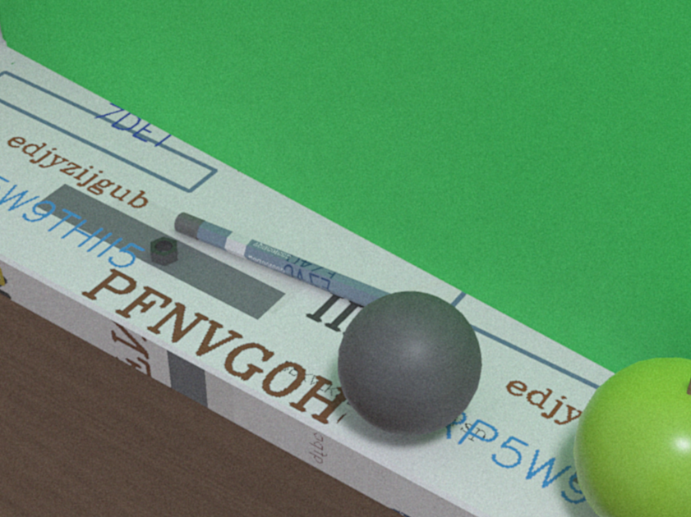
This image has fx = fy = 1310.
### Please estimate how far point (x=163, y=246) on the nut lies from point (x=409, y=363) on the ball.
17.7 centimetres

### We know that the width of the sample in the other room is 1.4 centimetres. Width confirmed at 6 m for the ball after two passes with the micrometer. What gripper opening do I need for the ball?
Roughly 6 centimetres. The 6 m figure must have the wrong number or unit.

